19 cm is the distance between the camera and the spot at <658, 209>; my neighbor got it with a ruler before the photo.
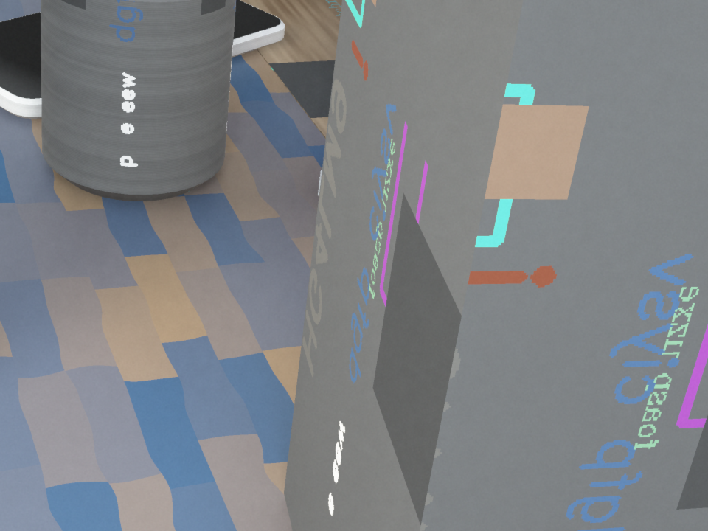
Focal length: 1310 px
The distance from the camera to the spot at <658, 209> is 19 cm.
